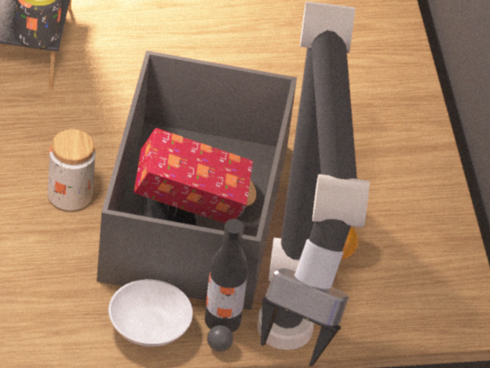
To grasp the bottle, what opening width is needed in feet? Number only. 0.2
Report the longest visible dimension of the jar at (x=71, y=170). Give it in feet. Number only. 0.5
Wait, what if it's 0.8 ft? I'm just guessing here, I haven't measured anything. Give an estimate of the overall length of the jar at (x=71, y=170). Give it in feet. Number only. 0.5
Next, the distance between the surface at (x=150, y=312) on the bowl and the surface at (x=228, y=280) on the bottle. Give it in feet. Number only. 0.6
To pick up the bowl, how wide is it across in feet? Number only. 0.4
